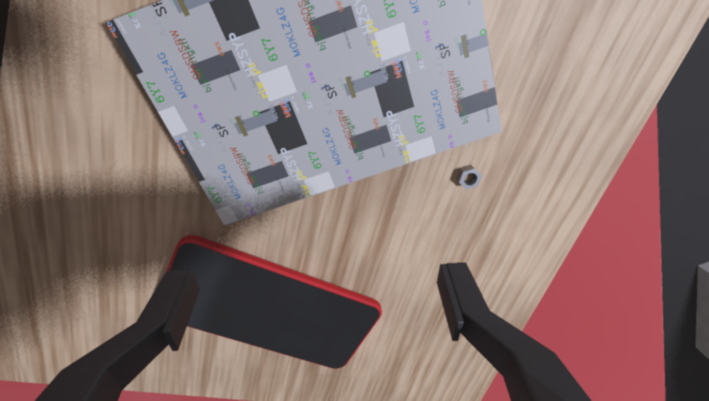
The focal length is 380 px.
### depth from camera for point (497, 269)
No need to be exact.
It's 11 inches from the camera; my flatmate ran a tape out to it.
11 inches

